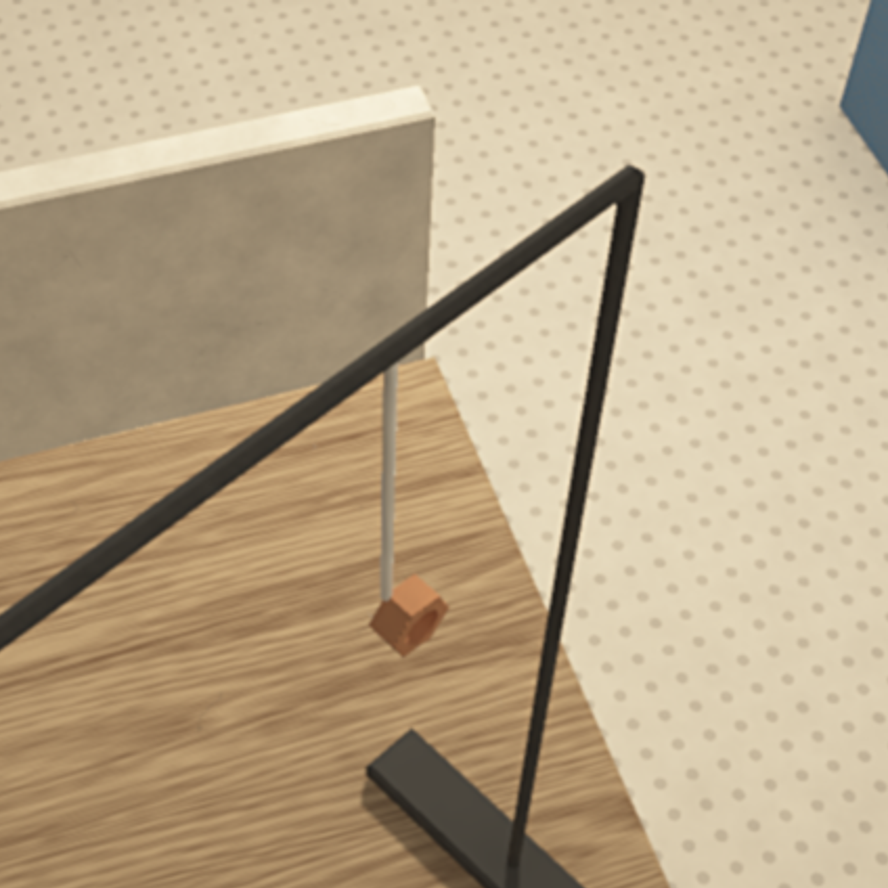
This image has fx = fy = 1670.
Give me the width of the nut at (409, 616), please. That'd be about 19 millimetres.
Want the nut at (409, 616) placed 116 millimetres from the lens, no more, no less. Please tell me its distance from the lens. Close to 455 millimetres.
